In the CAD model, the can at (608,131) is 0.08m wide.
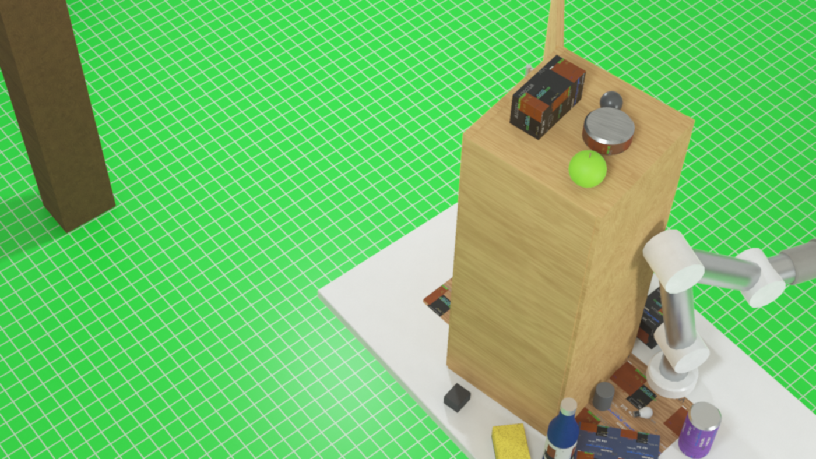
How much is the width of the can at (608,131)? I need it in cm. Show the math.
Real size: about 8.0 cm (as stated)
So the width is 8.0 cm.
